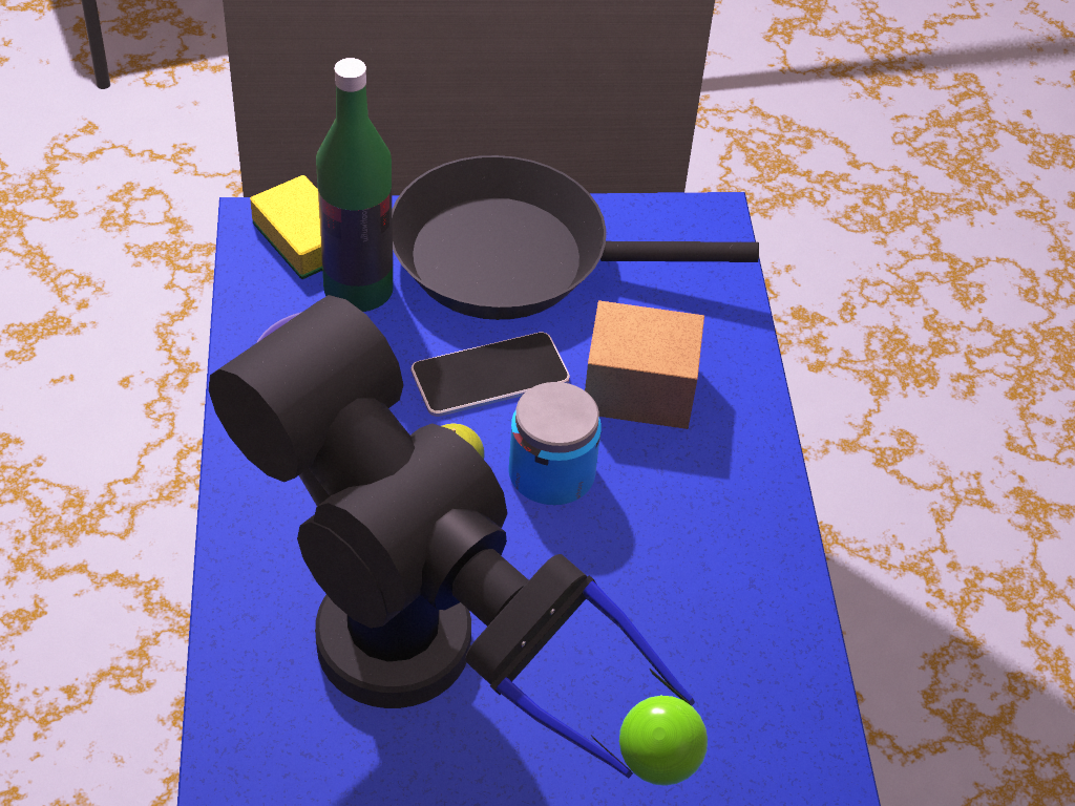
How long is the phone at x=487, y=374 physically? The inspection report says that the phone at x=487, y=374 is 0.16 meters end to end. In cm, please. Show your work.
True span ~ 16.0 cm (your figure)
Answer: 16.0 cm
